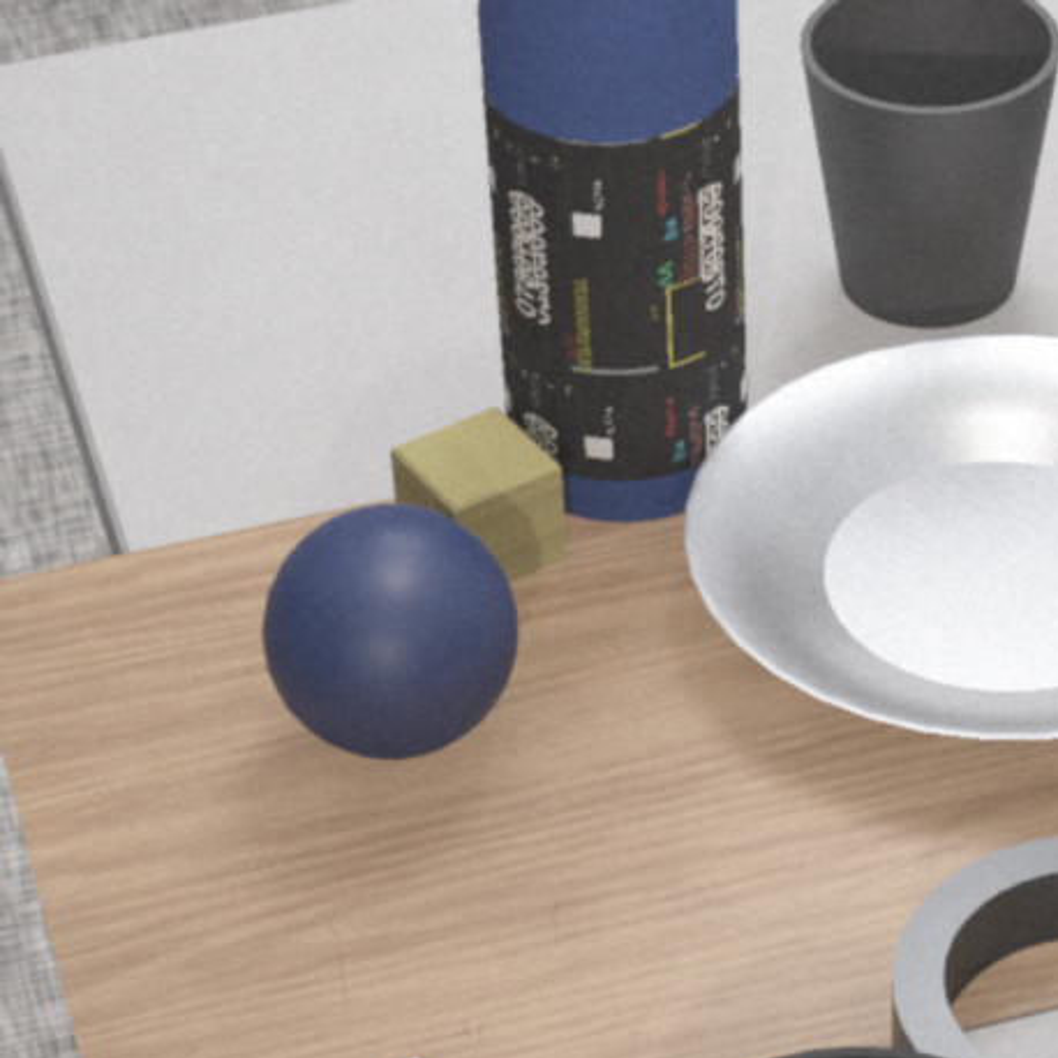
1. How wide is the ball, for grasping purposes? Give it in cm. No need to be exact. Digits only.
6
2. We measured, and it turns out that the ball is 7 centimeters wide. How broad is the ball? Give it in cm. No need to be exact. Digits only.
7
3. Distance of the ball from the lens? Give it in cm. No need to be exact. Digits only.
109
